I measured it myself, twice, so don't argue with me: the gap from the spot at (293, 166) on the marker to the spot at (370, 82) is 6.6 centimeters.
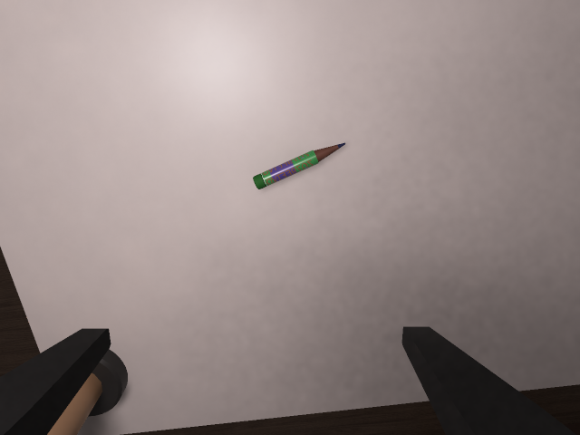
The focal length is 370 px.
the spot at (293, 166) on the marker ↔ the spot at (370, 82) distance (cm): 6.6
